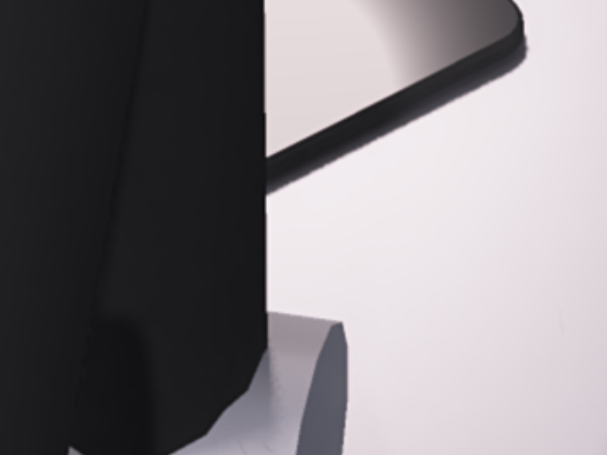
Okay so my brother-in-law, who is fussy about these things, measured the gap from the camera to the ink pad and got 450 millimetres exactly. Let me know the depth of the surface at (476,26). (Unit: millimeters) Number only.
1158
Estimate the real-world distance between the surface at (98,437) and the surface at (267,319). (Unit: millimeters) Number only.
49
